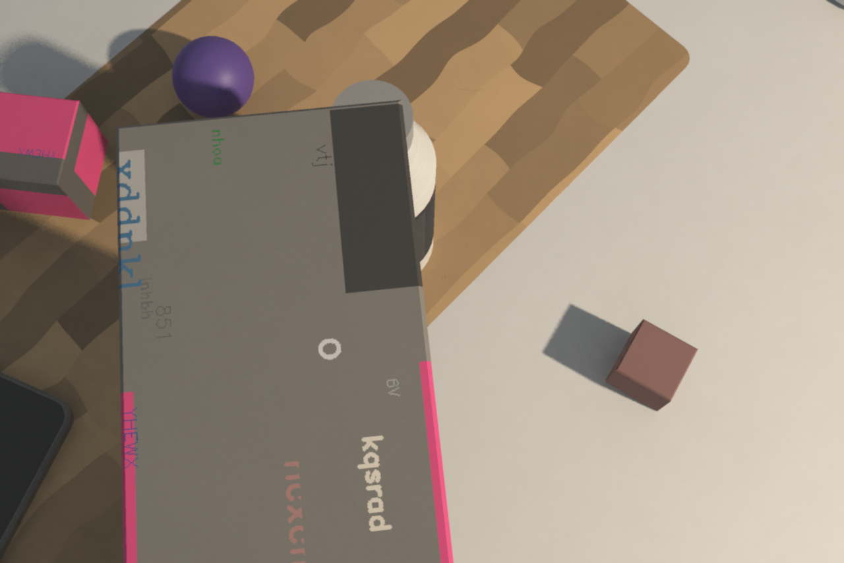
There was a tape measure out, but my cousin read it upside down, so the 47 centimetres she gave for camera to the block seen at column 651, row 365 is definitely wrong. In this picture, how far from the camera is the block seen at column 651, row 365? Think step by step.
Actual span ≈ 2.9 cm
Edge pixels: (622, 349), (681, 382)
Apparent span = √((681 − 622)² + (382 − 349)²) = 68 px
Focal length ≈ 990 px
Depth = focal length × actual span ÷ apparent span = 990 × 2.9 ÷ 68 = 42.2 cm
